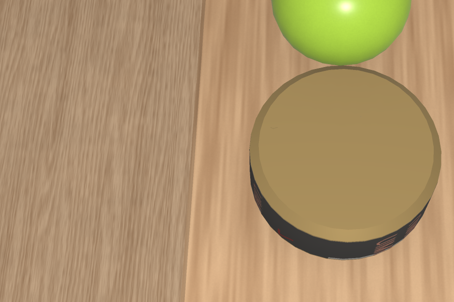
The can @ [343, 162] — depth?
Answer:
17 inches
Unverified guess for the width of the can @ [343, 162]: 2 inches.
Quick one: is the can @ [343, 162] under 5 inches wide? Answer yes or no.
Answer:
yes
